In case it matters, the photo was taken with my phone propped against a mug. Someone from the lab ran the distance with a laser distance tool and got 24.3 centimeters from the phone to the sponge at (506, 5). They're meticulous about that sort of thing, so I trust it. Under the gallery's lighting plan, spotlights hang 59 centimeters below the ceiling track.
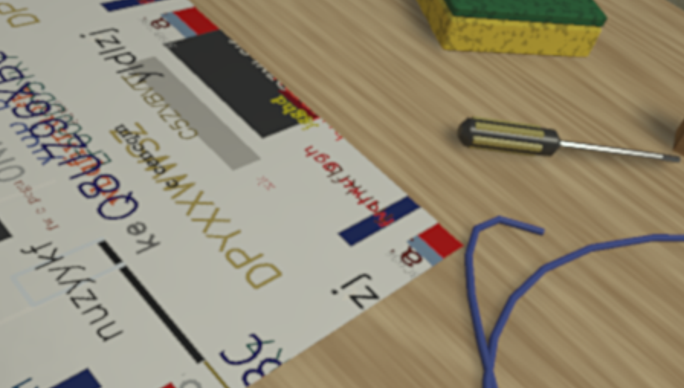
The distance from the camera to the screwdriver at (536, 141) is 20.6 centimeters.
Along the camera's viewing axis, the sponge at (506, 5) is 24.3 centimeters out.
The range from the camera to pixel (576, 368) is 15.5 centimeters.
